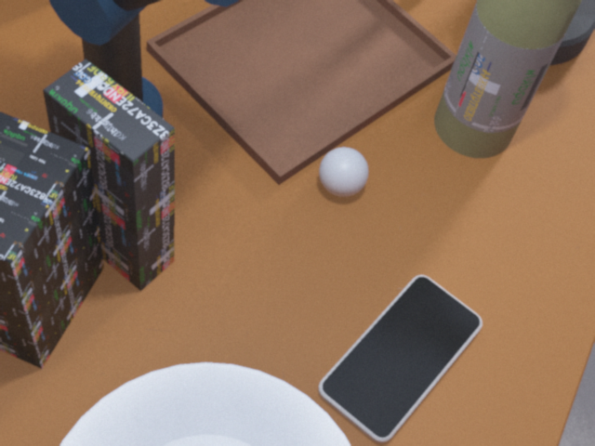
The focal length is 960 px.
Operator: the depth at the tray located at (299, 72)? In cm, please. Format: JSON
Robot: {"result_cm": 91.7}
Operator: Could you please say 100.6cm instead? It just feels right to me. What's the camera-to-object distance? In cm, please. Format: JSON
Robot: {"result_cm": 91.7}
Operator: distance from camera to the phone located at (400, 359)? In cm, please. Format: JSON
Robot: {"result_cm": 76.6}
